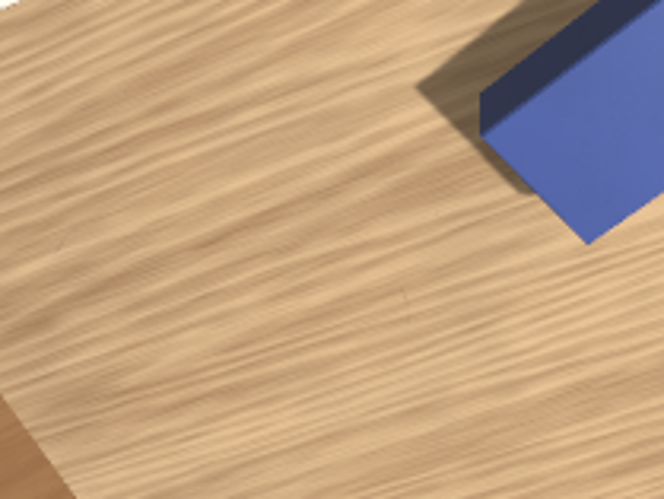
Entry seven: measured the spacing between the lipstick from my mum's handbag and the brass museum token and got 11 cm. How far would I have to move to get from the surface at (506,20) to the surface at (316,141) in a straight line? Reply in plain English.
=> Measured in 3D, the distance from the surface at (506,20) to the surface at (316,141) is 6.5 cm.
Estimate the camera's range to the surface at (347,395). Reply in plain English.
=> The distance between the lens and the surface at (347,395) is 43.3 cm.
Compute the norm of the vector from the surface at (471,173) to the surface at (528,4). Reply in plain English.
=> Between the surface at (471,173) and the surface at (528,4), the distance is 5.4 cm.
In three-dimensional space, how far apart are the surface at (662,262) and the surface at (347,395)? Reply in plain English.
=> The distance from the surface at (662,262) to the surface at (347,395) is 10.7 cm.
